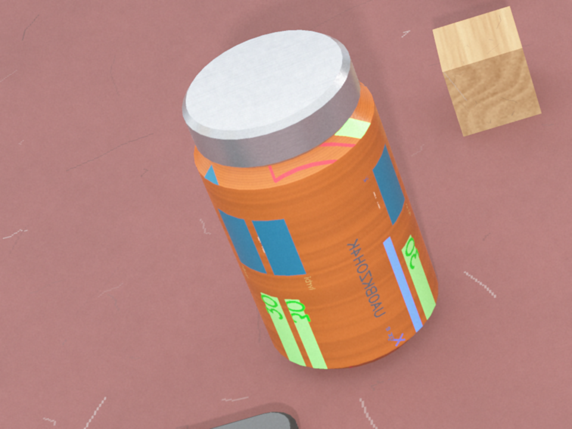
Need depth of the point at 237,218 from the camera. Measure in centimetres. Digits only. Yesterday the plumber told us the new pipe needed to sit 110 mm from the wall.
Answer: 61.8
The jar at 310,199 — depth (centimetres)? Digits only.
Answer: 60.5
